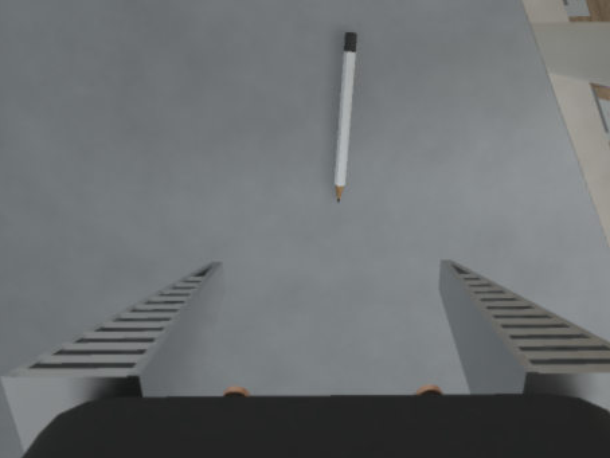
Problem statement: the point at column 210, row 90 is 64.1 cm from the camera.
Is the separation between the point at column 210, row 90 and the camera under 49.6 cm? No.
